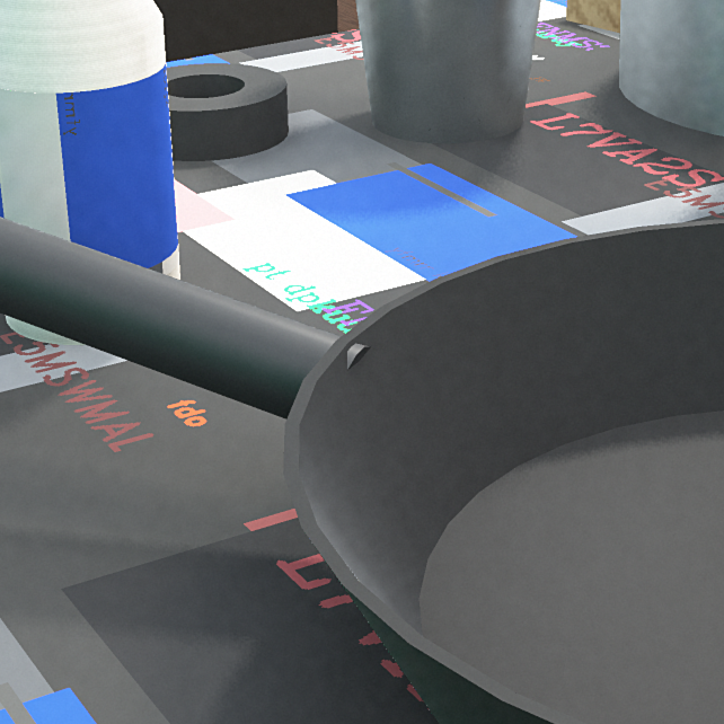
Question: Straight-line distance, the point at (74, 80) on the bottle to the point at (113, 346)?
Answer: 9.8cm

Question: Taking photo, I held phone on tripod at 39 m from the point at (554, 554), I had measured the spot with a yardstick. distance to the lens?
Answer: About 38.6cm, going by the photo. Is 39 m a typo?

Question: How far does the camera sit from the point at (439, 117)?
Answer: 65.5cm

